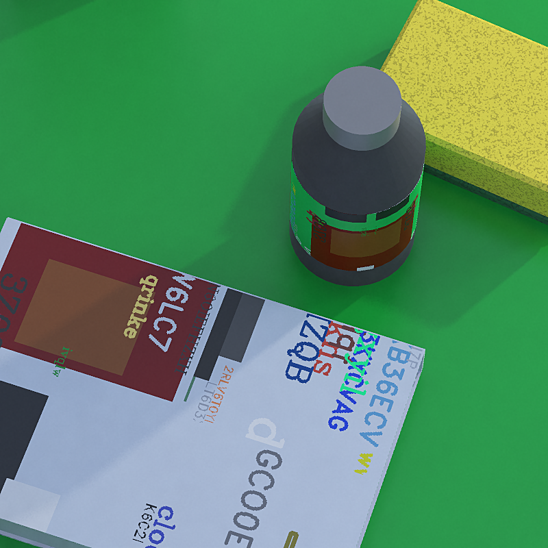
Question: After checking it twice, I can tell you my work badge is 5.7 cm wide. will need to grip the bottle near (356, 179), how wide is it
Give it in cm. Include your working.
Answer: Depth: about 108.4 cm
Endpoints: (291, 172), (421, 179)
Apparent size = sqrt((421 - 291)^2 + (179 - 172)^2) = 130 px
Focal length: about 2750 px
Real size = depth * apparent size / focal length = 108.4 * 130 / 2750 = 5.1 cm
